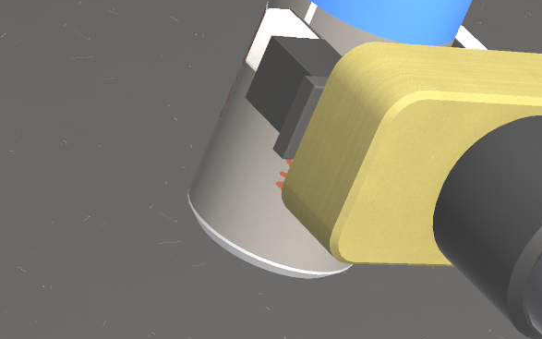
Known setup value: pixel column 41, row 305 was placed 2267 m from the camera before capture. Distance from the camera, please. That 2267 m doesn't fit this picture. I'd estimate 2267 millimetres.
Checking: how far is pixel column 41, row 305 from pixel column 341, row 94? around 1245 millimetres
